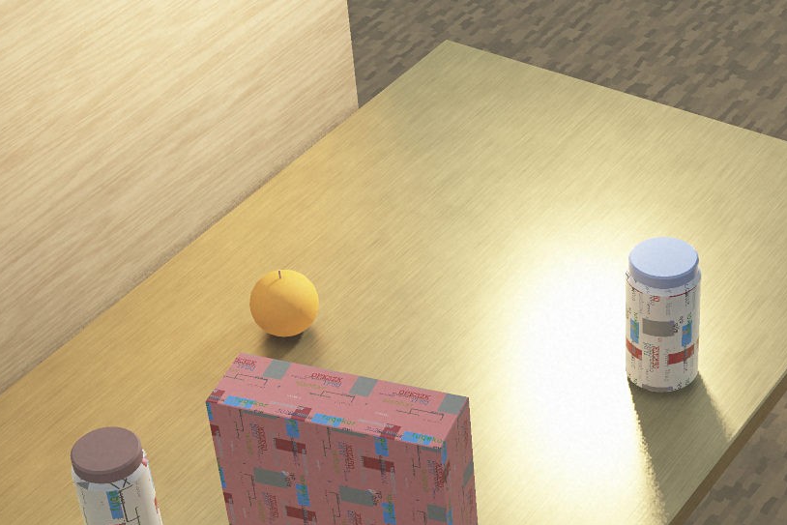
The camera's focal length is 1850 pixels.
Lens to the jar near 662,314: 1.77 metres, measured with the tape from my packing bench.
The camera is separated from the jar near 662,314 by 1.77 metres.
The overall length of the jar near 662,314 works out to 0.16 metres.
